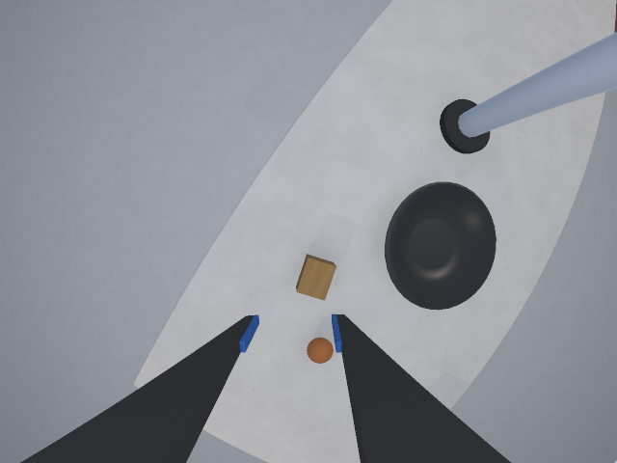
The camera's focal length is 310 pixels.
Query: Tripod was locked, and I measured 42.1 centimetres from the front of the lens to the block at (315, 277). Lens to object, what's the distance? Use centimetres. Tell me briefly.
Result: 42.1 centimetres.
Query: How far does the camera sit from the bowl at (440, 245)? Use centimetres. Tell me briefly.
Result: Depth: 46.1 centimetres.
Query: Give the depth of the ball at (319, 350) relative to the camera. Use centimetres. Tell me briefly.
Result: It's 42.8 centimetres away.
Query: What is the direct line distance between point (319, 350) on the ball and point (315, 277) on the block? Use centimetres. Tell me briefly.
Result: 10.9 centimetres
